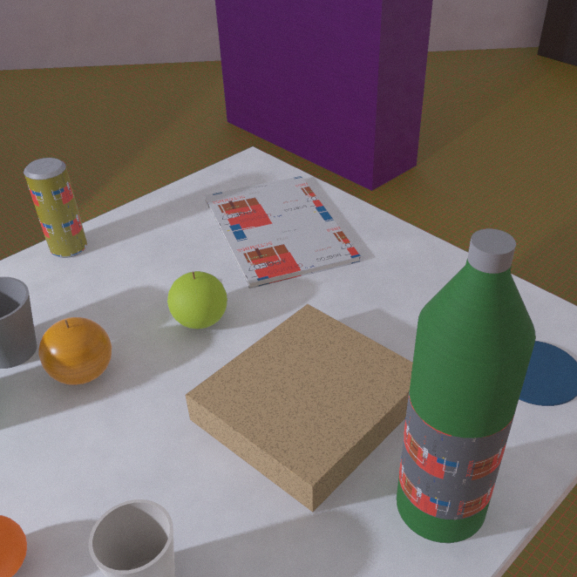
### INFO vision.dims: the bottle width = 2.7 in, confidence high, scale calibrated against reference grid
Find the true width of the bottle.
2.7 in

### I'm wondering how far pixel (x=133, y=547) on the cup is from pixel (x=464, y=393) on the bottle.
10.5 in

